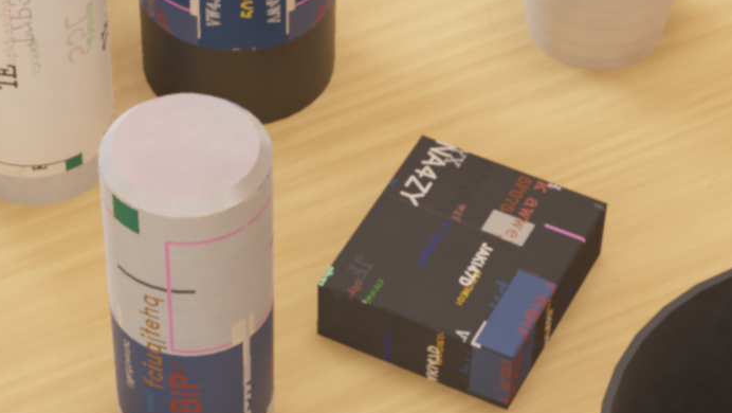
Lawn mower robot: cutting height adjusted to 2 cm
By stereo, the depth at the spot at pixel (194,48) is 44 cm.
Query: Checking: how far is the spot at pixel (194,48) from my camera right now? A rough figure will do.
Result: 44 cm.
